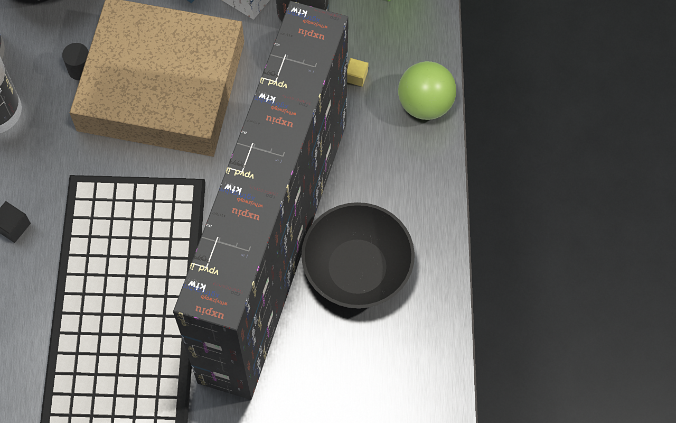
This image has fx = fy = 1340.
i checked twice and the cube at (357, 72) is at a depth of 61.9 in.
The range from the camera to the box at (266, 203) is 49.8 in.
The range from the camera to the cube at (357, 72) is 61.9 in.
